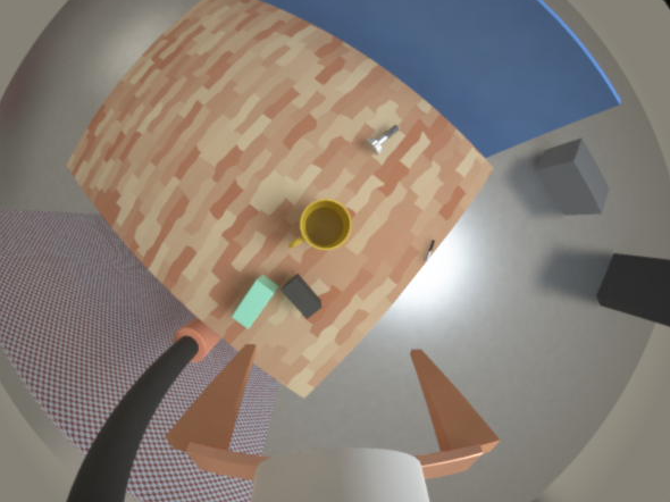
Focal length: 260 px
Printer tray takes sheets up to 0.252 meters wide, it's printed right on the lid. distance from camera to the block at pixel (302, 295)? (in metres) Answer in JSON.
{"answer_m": 0.488}
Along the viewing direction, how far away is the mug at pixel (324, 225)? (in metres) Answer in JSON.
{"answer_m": 0.538}
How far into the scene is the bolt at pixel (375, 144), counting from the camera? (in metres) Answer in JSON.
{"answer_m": 0.5}
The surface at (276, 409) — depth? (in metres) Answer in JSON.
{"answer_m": 1.318}
